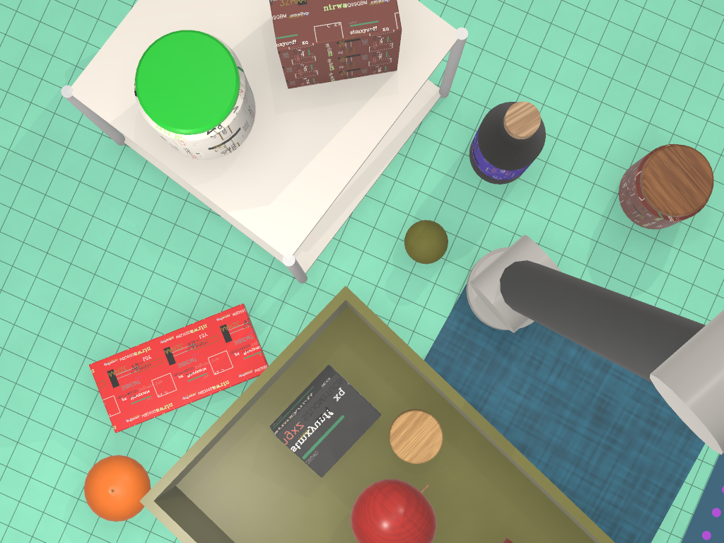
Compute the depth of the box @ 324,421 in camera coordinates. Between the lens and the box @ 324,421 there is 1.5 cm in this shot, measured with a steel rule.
That 1.5 cm doesn't fit this picture. I'd estimate 1.51 meters.
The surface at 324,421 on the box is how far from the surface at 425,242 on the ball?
0.2 meters
